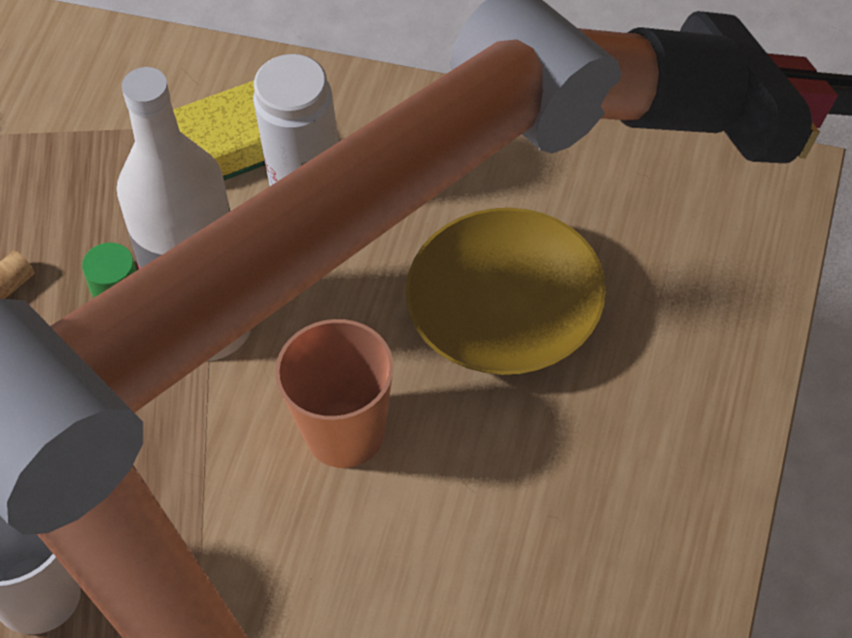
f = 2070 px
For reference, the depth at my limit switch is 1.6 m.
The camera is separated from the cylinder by 1.65 m.
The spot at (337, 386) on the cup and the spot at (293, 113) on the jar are 0.21 m apart.
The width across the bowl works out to 0.16 m.
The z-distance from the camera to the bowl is 1.68 m.
